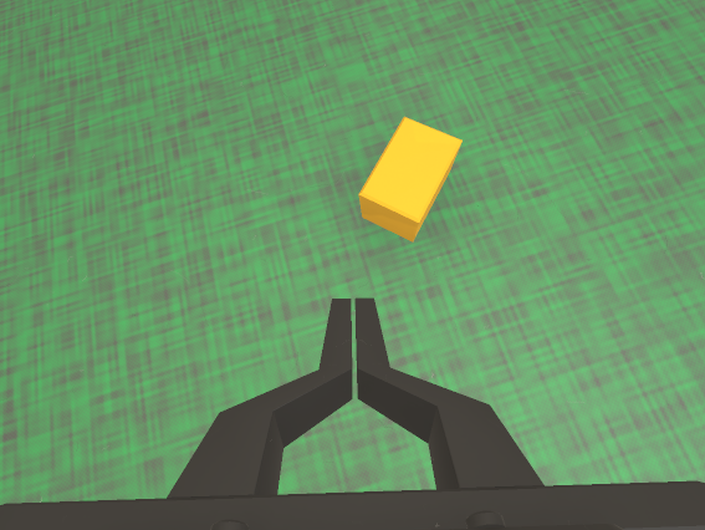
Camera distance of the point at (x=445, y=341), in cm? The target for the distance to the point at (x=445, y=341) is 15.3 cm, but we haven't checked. 14.5
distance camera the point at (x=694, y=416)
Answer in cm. 13.1
